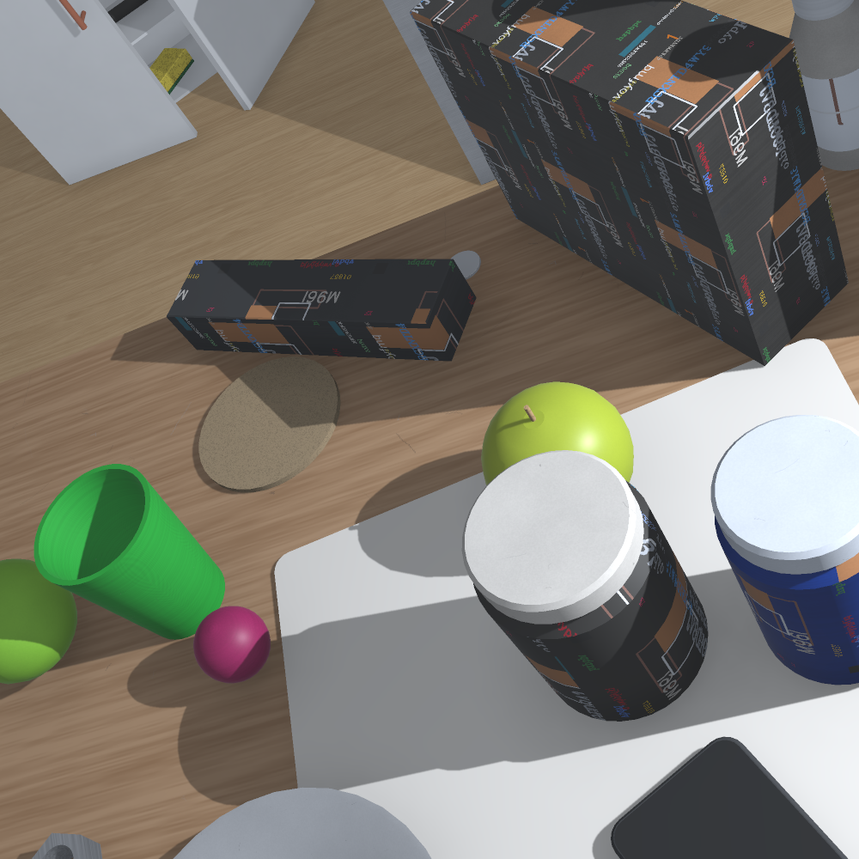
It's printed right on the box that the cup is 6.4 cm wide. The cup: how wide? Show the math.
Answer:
Physical size = 6.4 cm (as stated)
No estimate is needed, so the answer is 6.4 cm.
